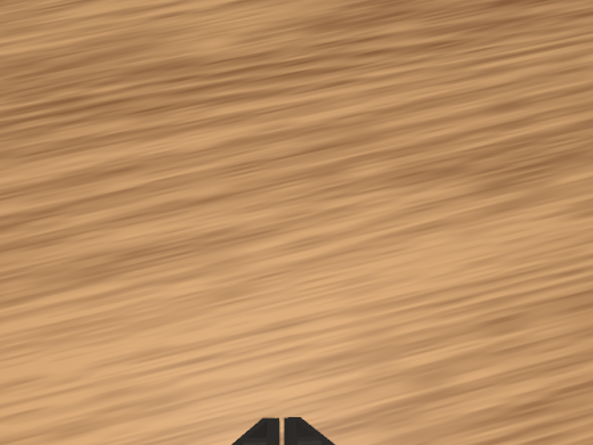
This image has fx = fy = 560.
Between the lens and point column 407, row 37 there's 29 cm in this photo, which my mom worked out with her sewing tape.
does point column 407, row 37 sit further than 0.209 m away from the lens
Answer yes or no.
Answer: Yes.
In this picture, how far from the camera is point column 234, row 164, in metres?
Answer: 0.268 m.
